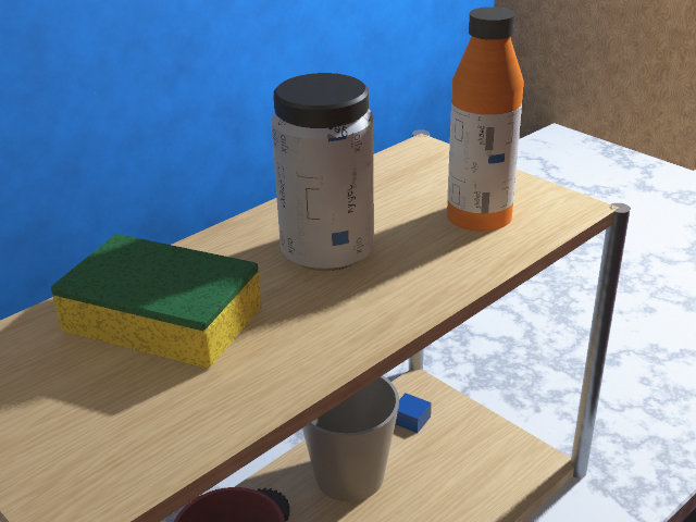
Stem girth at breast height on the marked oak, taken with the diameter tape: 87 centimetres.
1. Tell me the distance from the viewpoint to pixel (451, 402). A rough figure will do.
about 89 centimetres
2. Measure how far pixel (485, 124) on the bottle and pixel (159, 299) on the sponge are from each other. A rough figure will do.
about 25 centimetres
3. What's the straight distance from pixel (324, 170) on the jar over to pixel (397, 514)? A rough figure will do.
about 35 centimetres
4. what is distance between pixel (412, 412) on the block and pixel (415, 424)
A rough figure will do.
about 1 centimetre
